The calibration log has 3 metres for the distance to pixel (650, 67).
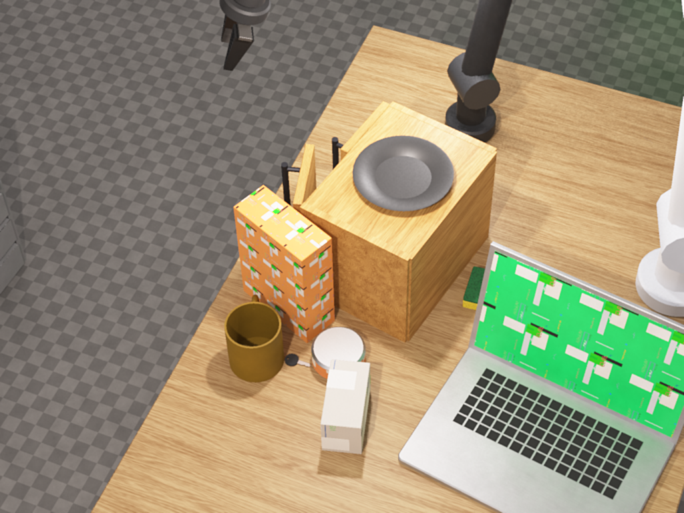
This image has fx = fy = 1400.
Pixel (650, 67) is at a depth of 3 metres.
